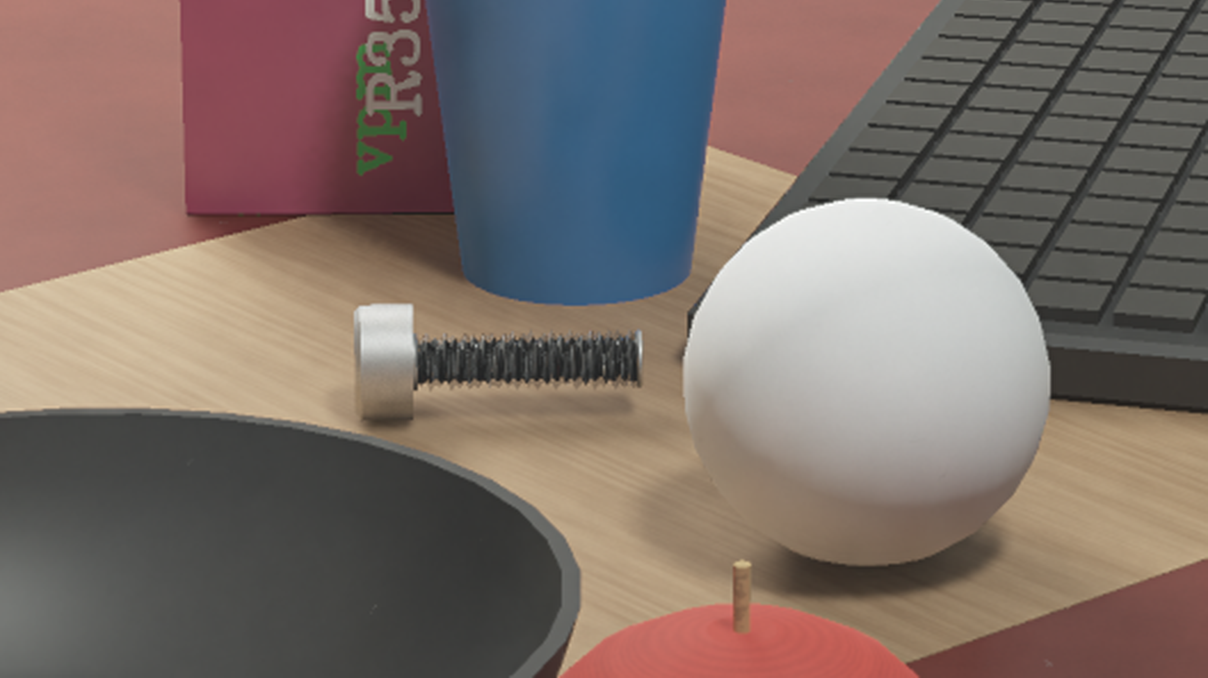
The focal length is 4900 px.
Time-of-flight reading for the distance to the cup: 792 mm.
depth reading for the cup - 792 mm.
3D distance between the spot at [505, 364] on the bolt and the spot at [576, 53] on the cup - 62 mm.
